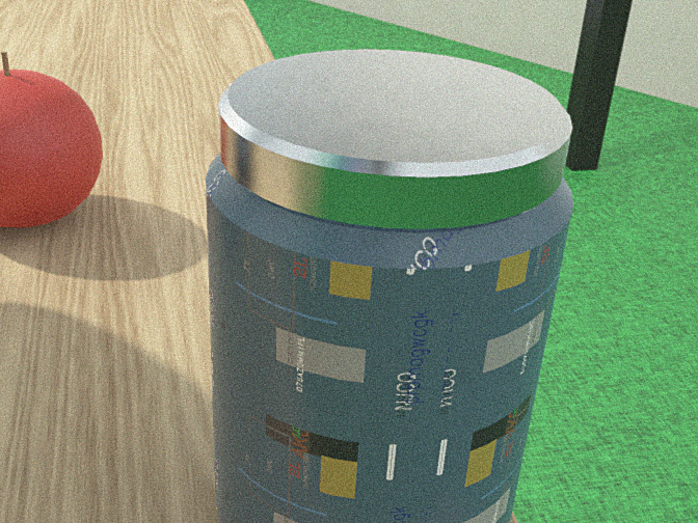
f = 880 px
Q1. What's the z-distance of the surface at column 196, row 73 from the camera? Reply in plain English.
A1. The camera sees the surface at column 196, row 73 at a depth of 60.4 centimeters.

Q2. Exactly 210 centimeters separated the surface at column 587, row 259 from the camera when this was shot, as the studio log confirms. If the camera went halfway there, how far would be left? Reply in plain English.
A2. That would be 105 centimeters.

